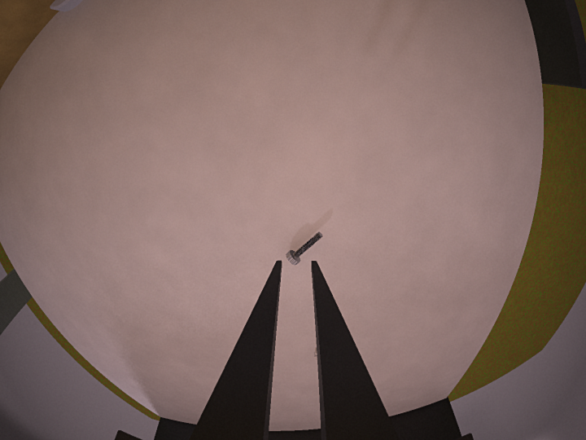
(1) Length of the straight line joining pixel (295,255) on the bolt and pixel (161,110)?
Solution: 0.179m
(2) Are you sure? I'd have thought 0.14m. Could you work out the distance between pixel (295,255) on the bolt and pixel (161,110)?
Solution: 0.179m
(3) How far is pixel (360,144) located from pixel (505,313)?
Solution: 2.741m
